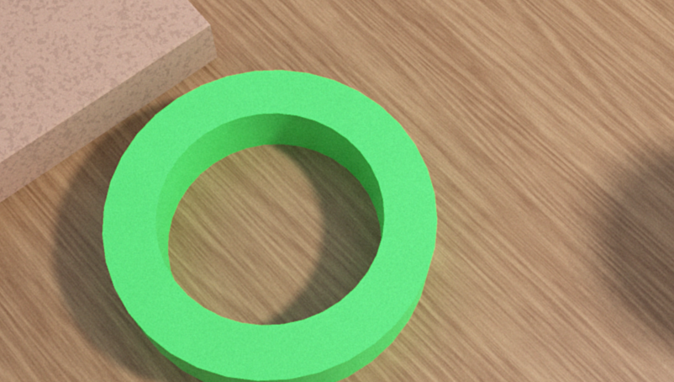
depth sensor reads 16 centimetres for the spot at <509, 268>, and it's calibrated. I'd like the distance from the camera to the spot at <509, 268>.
16 centimetres.
